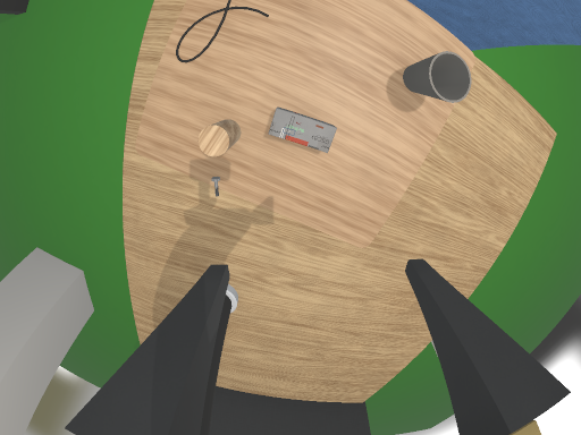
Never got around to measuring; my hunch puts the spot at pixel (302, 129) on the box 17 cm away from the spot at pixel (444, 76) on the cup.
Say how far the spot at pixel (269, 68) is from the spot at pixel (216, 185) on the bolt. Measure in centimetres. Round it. 20
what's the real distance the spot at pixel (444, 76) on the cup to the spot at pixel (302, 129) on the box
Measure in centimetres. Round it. 22
